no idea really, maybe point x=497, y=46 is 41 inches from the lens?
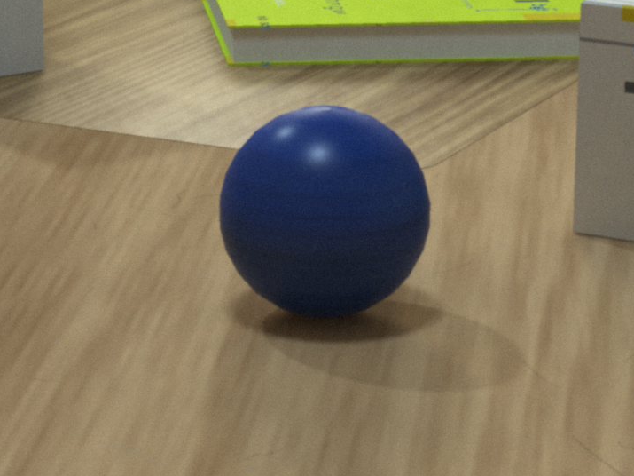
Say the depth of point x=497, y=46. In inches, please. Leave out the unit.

42.7

